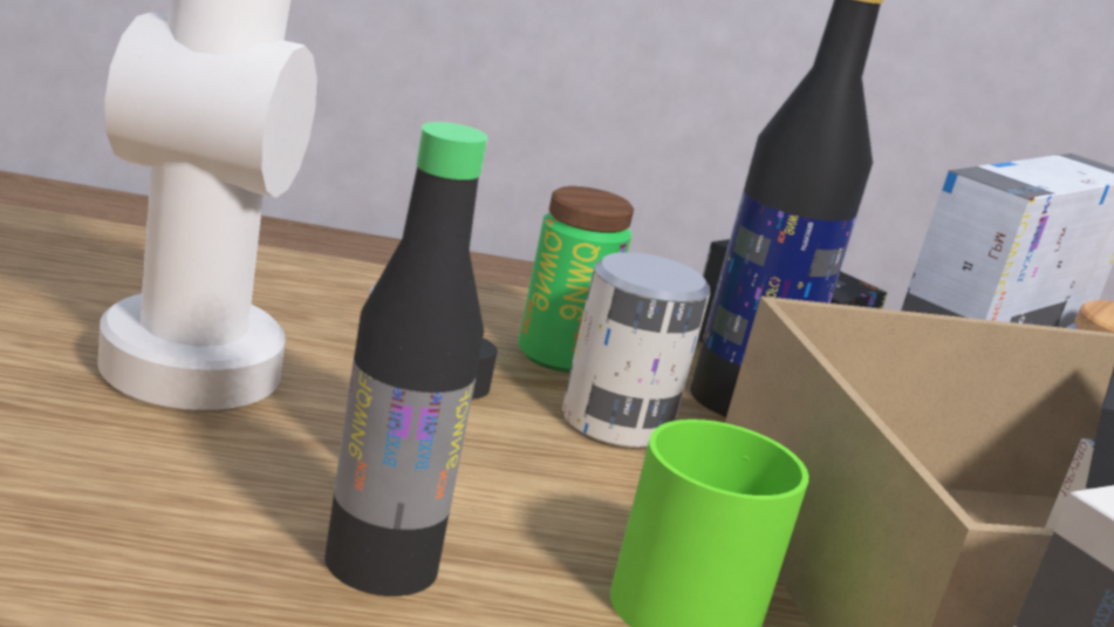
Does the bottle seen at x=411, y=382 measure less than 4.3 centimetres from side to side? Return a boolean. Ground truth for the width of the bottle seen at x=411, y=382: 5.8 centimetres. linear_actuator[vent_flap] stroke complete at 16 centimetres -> False
